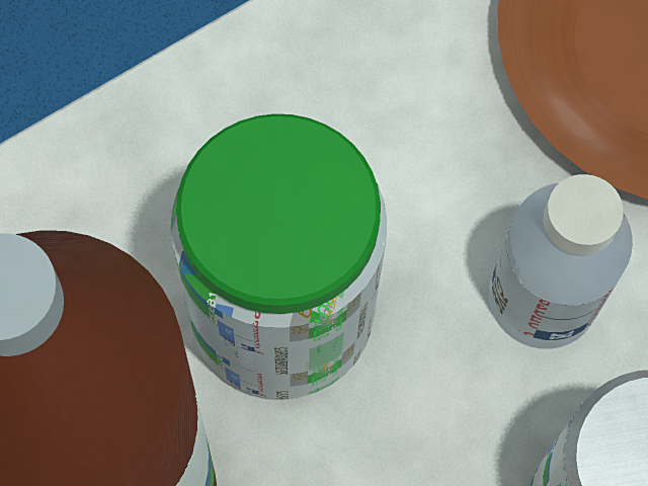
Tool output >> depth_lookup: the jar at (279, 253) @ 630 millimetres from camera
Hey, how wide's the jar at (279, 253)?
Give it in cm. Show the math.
Depth ≈ 63.0 cm (given)
Opposite edges: (175, 256), (383, 256)
Apparent size = 383 - 175 = 208 px
Focal length ≈ 1610 px
Actual size = depth × apparent size / focal length = 63.0 × 208 / 1610 = 8.1 cm
